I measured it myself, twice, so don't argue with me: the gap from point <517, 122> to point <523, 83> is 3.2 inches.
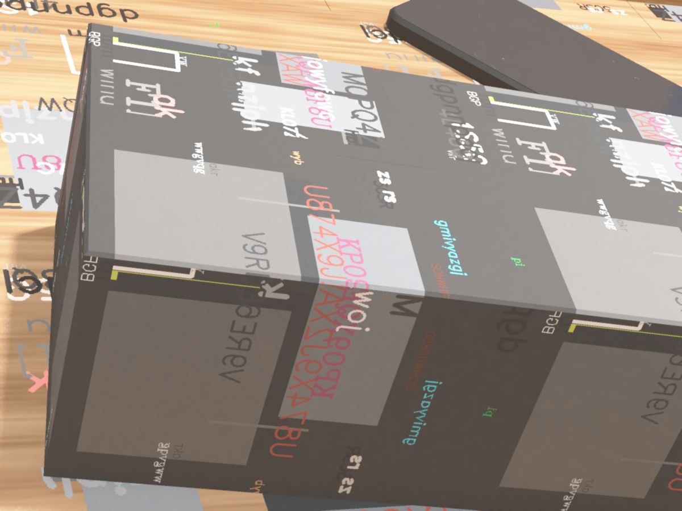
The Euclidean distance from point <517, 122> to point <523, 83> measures 3.2 inches.
